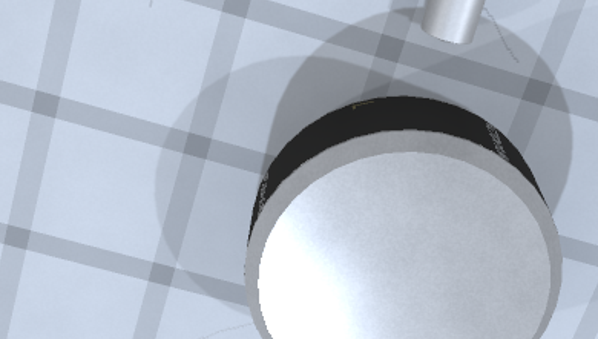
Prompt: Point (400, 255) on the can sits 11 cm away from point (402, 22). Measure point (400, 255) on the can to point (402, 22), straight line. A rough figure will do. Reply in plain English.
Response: Straight-line distance, point (400, 255) on the can to point (402, 22): 11 cm.

